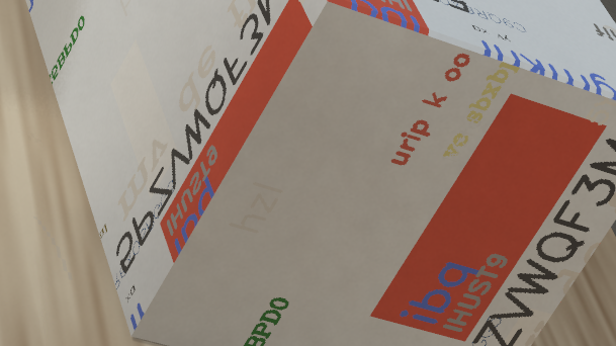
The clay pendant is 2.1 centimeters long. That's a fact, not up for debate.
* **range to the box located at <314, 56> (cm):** 37.8
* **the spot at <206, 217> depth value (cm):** 39.2
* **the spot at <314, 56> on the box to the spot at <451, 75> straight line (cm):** 2.5
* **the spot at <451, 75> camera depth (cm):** 38.8
